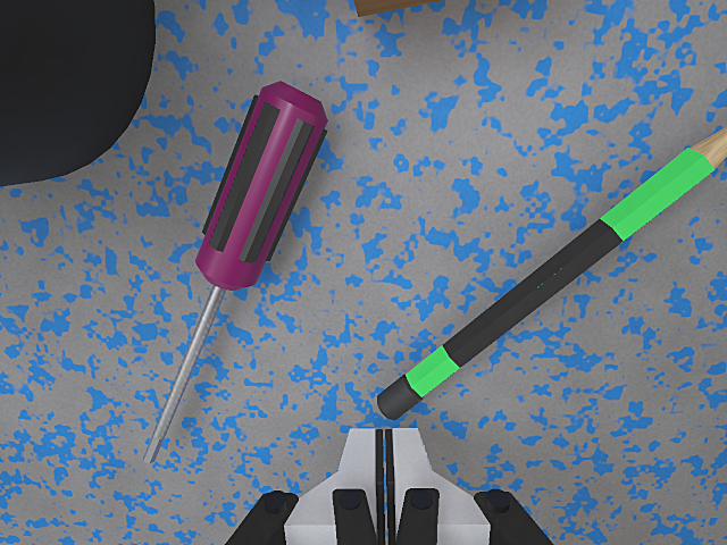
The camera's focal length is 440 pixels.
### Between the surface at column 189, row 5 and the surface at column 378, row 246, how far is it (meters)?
~0.071 metres

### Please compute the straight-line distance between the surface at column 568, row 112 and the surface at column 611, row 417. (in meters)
~0.085 metres

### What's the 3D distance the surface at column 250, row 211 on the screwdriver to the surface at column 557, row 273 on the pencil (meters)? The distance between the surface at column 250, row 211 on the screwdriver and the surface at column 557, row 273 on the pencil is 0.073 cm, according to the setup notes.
I think there's been a mix-up: it looks like 0.073 metres, not 0.073 cm.

